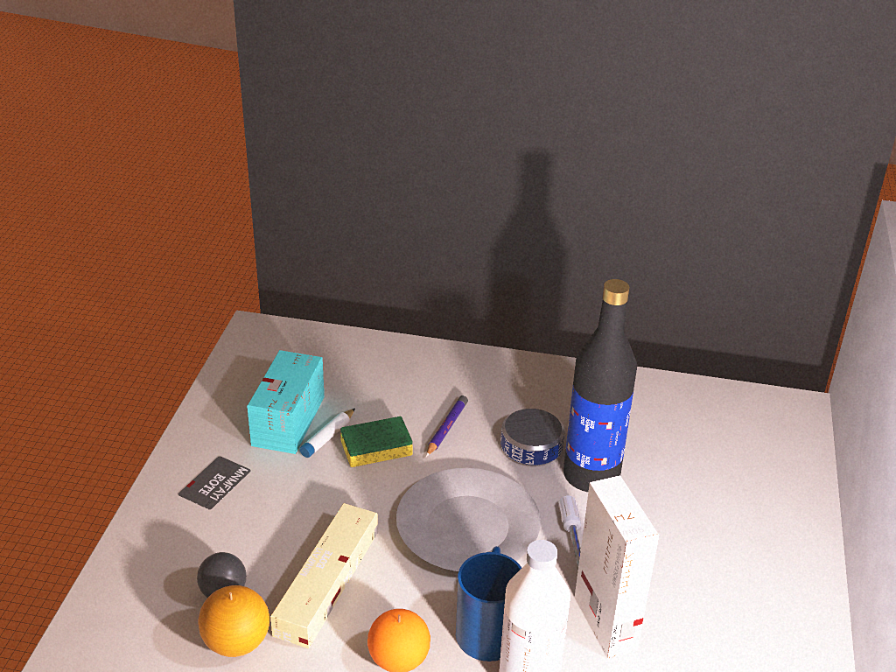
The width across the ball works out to 0.2 feet.
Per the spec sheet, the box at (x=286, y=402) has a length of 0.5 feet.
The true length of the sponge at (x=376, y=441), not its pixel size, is 0.3 feet.
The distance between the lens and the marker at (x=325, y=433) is 5.6 feet.
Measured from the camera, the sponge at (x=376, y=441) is 5.5 feet away.
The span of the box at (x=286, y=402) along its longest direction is 0.5 feet.
